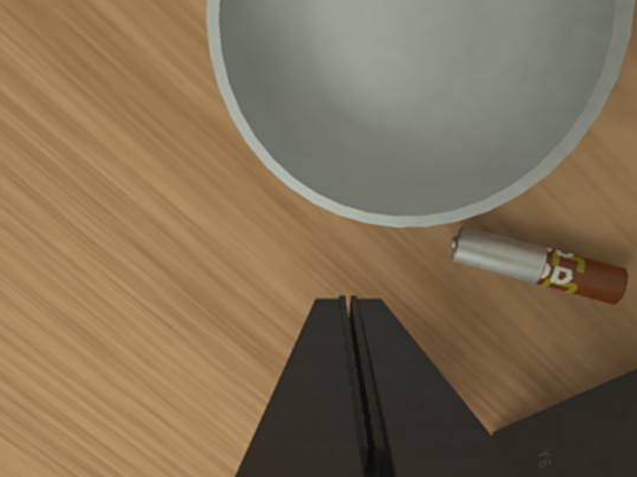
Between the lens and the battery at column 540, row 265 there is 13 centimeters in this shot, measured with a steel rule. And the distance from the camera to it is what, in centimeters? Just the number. 13
